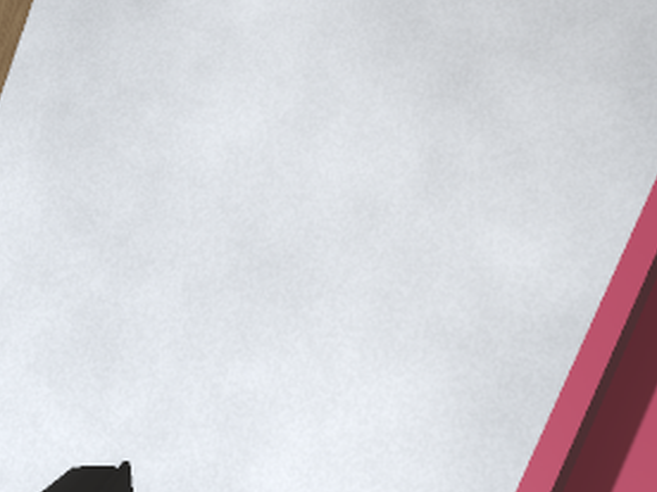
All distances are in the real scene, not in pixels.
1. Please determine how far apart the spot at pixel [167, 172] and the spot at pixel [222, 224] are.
around 1.7cm
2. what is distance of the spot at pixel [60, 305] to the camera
around 21.5cm
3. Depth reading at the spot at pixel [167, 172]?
around 21.4cm
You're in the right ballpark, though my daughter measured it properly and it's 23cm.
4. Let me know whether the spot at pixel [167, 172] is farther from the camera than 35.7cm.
nope
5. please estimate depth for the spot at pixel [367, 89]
around 21.8cm
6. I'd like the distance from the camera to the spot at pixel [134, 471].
around 21.7cm
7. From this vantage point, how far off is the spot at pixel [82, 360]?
around 22.7cm
